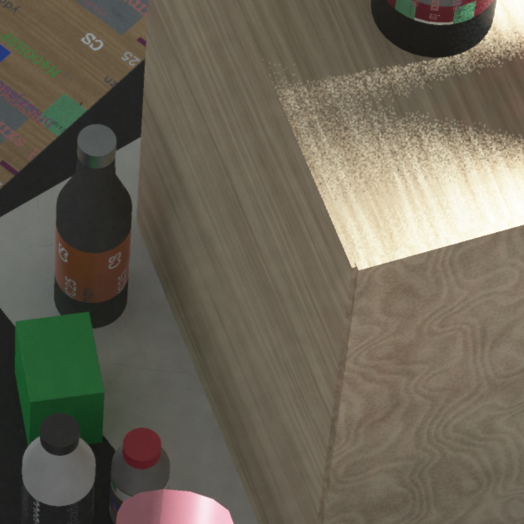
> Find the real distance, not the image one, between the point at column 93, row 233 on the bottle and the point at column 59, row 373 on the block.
~0.11 meters.
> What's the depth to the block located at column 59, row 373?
~3.42 meters.
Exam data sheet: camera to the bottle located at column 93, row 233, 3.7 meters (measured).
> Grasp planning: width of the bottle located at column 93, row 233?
~0.06 meters.
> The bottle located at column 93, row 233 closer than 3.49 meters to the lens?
Nope.
